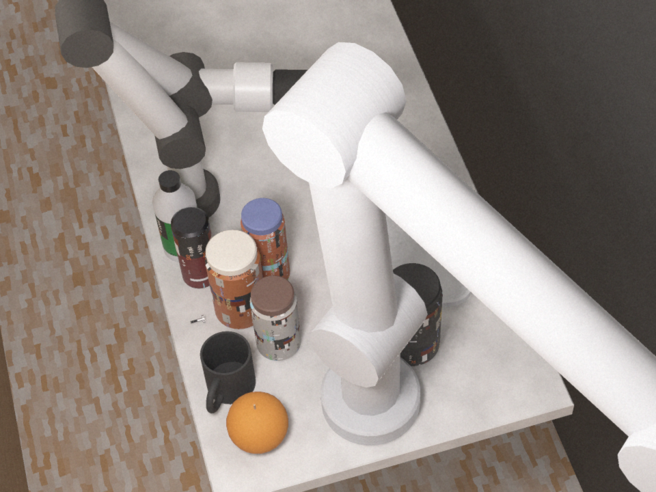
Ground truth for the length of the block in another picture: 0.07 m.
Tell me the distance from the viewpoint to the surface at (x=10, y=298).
2.87 m
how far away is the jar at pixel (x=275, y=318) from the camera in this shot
1.78 m
